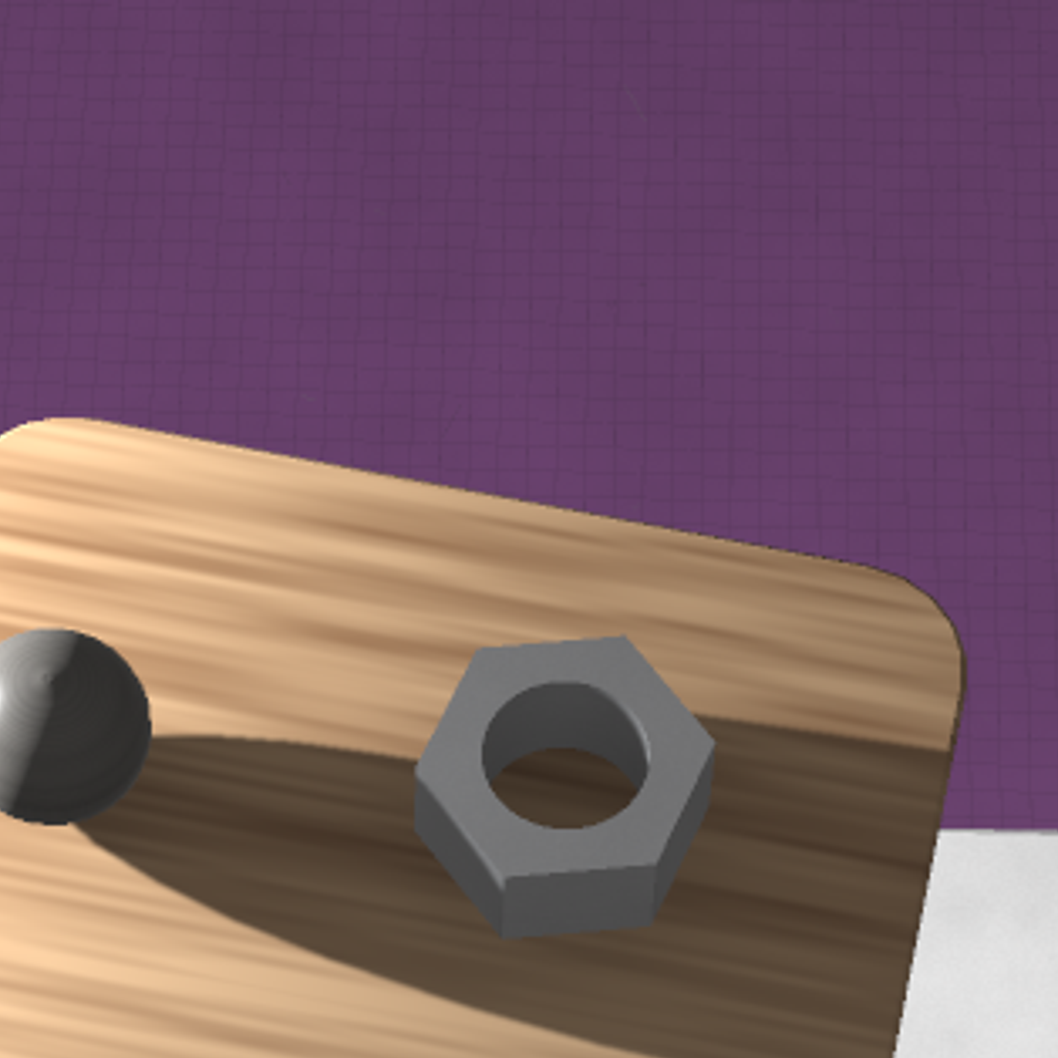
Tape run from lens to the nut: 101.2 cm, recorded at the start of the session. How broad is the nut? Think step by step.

Depth = 101.2 cm (from the question)
Edge pixels: (416, 800), (708, 774)
Span in pixels = √((708 - 416)² + (800 - 774)²) = 293 px
Focal length ≈ 5580 px
Physical span = depth · span in pixels / focal length = 101.2 · 293 / 5580 = 5.3 cm
